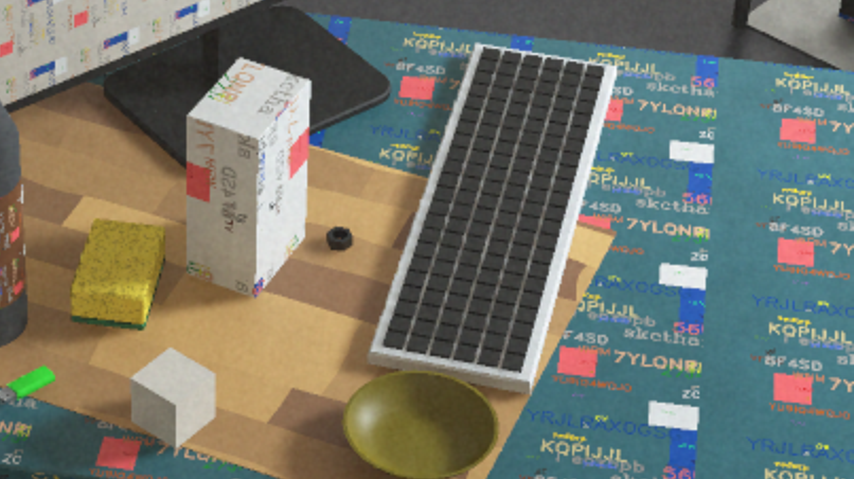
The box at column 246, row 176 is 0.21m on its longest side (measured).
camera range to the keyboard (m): 2.49
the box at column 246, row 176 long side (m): 0.21
